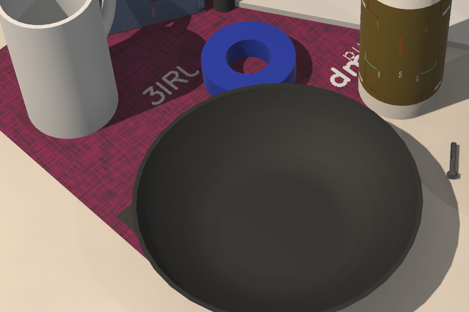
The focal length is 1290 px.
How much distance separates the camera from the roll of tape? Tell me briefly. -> Roughly 928 mm from the viewpoint.
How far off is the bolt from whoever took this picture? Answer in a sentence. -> That's 870 mm.
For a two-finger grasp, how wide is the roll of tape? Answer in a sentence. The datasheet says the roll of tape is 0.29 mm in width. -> Roughly 67 mm. The 0.29 mm figure must have the wrong number or unit.
